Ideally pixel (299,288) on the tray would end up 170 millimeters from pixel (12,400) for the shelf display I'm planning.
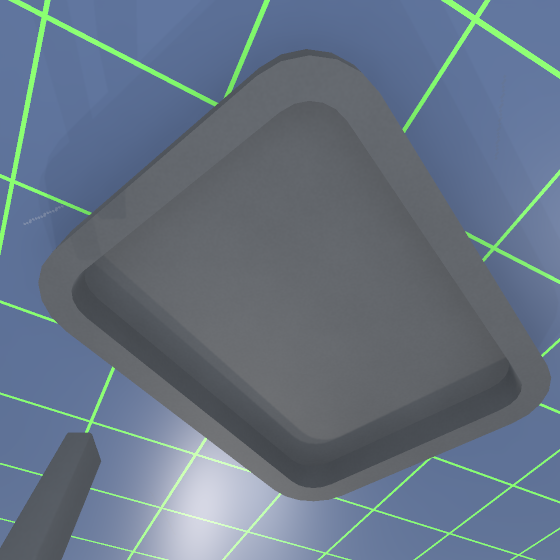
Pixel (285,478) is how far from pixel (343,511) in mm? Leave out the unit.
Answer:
47
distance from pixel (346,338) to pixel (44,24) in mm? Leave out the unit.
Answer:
103
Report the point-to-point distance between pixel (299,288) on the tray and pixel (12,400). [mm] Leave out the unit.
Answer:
104
